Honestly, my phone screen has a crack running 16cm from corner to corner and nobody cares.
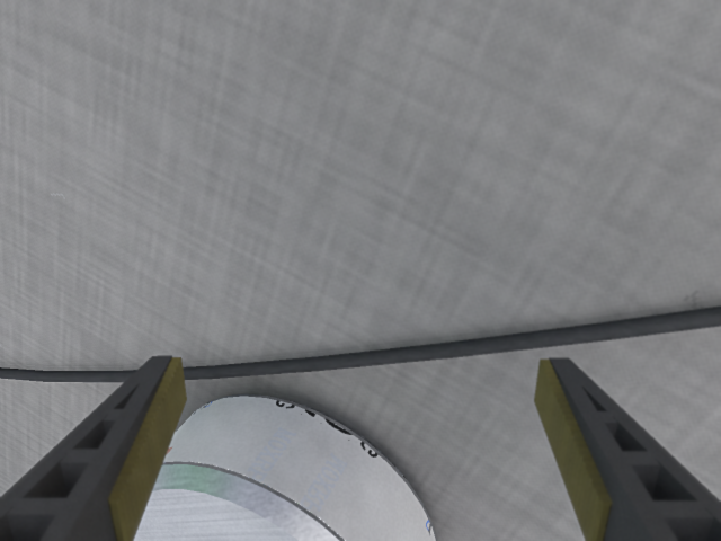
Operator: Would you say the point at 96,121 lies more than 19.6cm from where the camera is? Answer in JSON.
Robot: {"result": false}
